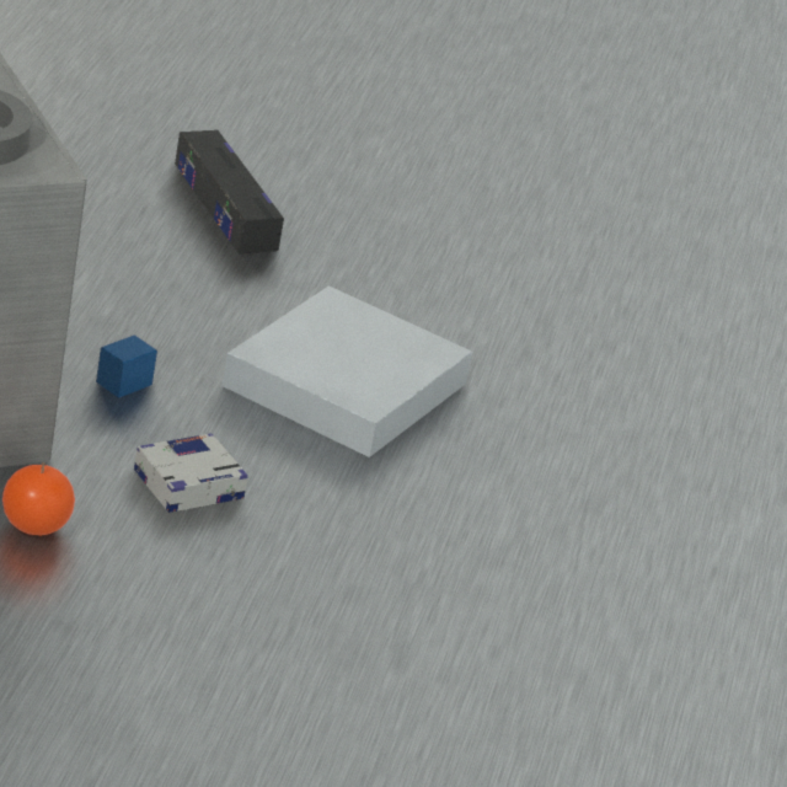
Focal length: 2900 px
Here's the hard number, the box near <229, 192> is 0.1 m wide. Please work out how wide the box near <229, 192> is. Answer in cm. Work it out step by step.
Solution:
Physical size = 10.0 cm (your figure)
Answer: 10.0 cm
